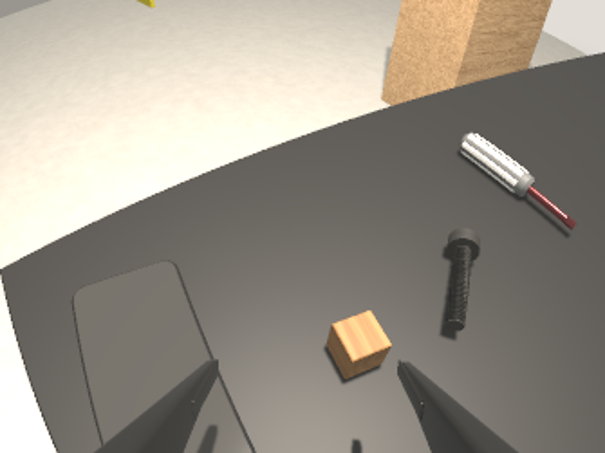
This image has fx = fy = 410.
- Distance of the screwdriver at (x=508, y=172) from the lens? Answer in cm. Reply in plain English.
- Depth: 32 cm.
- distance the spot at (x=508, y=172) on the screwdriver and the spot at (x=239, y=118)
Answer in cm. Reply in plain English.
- I get 136 cm.
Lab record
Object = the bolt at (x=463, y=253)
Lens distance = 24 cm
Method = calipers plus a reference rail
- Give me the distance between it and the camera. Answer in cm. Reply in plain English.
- The stated value is 24 cm.
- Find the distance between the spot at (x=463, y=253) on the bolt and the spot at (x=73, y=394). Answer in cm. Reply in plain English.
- It comes to 24 cm.
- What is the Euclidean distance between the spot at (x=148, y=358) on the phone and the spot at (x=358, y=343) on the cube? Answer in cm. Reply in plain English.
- I get 10 cm.
